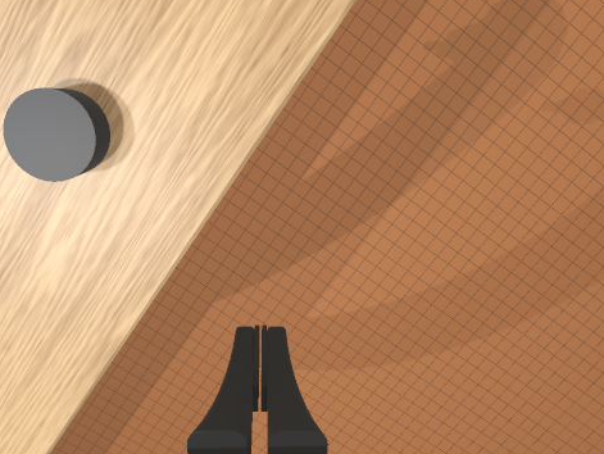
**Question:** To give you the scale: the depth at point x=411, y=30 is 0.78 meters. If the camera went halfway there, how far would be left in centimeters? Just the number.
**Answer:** 39

